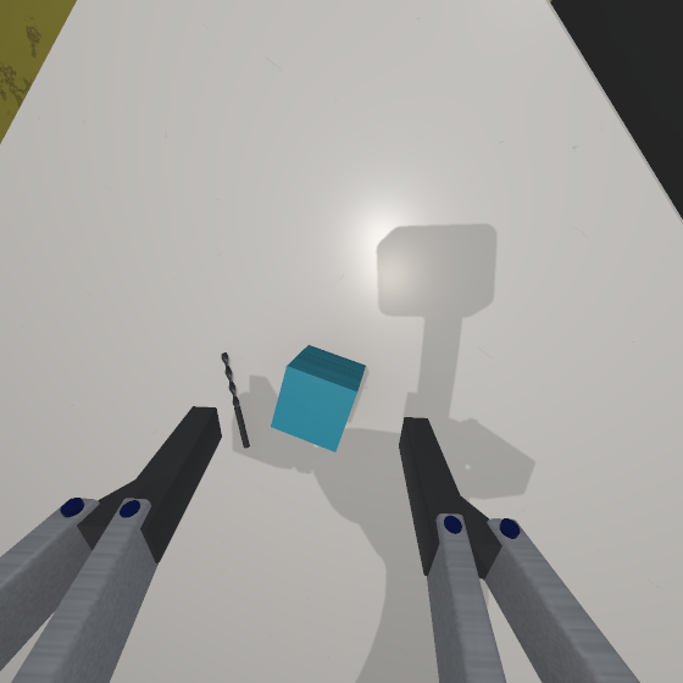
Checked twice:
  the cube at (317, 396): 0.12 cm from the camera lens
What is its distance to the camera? It looks closer to 0.124 m, so I'd double-check that 0.12 cm.
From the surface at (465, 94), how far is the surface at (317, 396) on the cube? Somewhere around 0.129 m.
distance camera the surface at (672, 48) Around 0.411 m.
